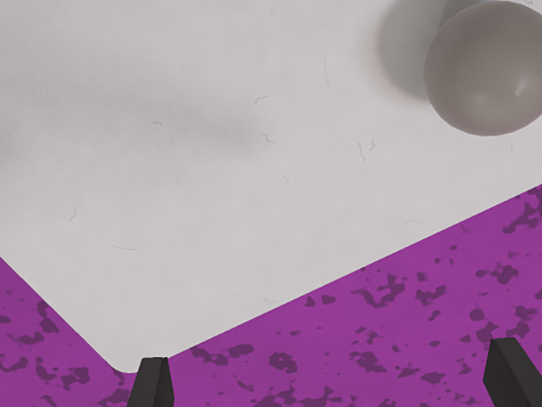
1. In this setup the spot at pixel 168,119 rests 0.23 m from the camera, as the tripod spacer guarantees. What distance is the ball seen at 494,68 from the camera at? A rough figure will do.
0.18 m
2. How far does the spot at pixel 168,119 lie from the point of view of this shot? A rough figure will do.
0.23 m
